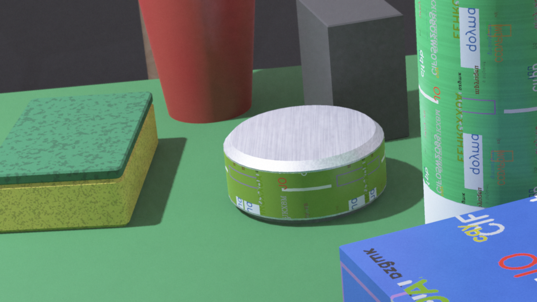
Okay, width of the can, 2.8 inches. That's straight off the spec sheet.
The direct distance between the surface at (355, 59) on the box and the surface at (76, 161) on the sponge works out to 5.7 inches.
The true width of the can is 2.8 inches.
